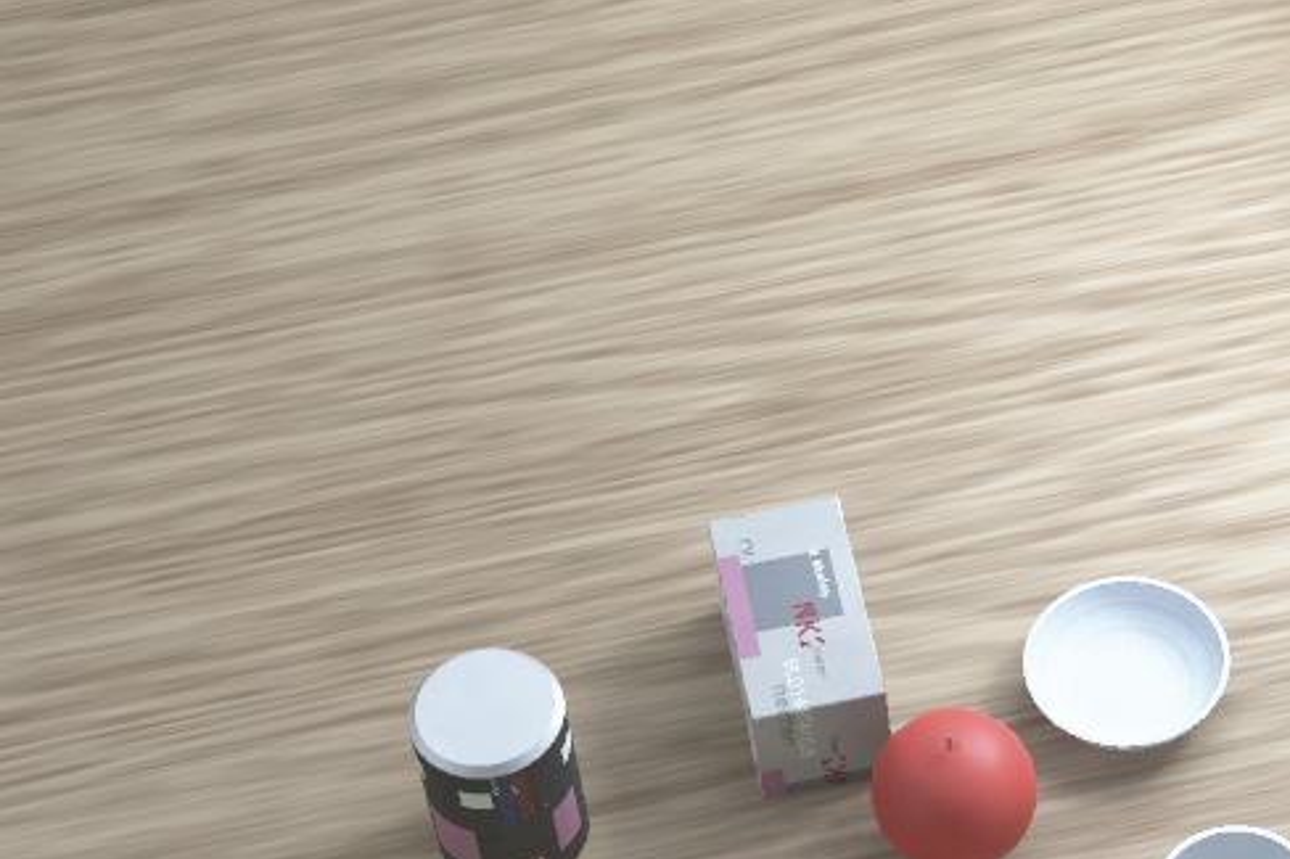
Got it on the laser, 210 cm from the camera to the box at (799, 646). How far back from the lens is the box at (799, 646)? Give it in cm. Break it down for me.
Distance: about 210.0 cm (your figure)
So the depth is 210.0 cm.
